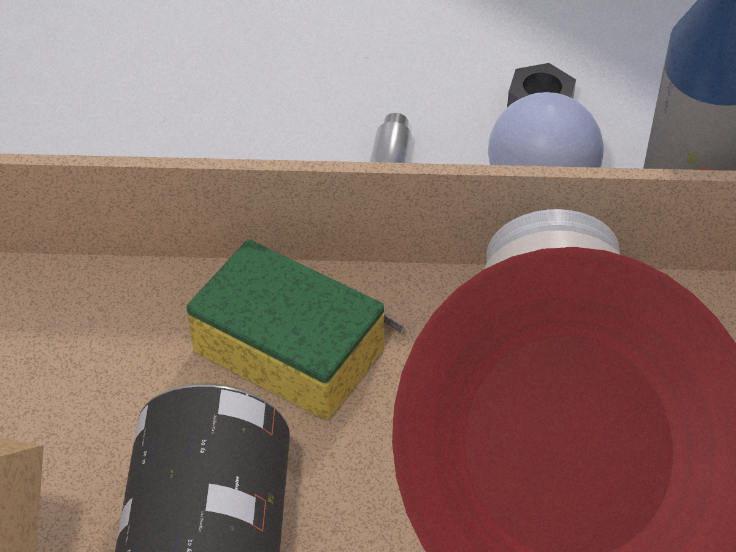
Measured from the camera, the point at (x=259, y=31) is 95 centimeters away.
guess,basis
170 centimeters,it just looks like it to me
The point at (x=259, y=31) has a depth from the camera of 95 centimeters.
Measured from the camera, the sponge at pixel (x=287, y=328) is 73.1 centimeters away.
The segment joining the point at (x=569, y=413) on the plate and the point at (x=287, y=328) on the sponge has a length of 15.6 centimeters.
